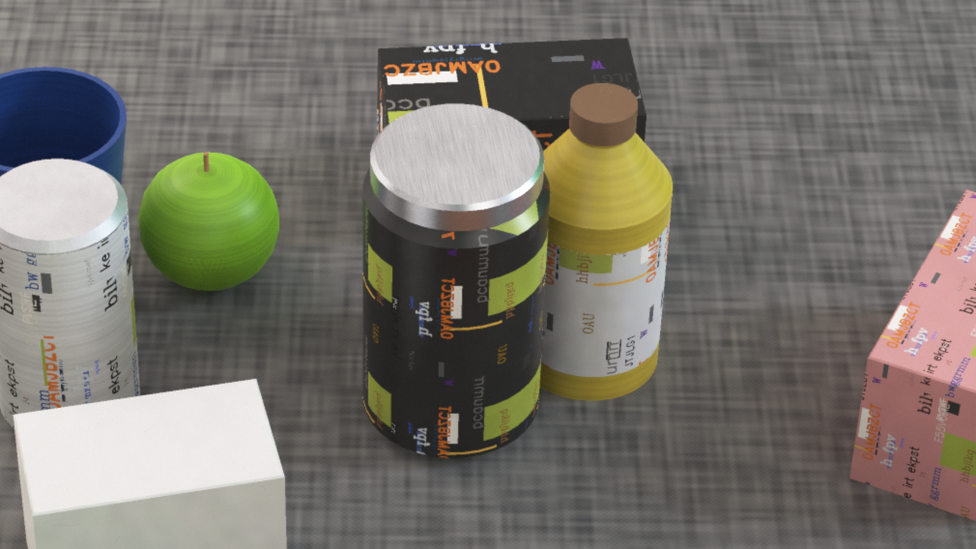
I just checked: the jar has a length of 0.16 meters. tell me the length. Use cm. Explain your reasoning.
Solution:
Actual span = 16.0 cm (given)
Answer: 16.0 cm
